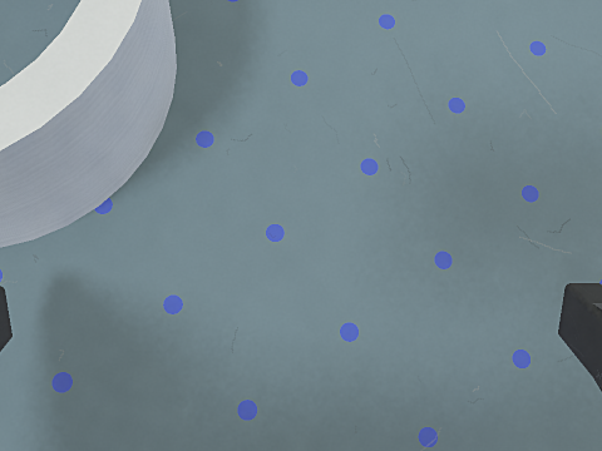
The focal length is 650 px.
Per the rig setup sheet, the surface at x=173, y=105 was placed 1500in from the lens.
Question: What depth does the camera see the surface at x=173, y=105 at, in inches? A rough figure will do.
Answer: About 6in, going by the photo. Is 1500in a typo?

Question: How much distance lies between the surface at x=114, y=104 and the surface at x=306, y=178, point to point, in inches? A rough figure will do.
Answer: About 2in

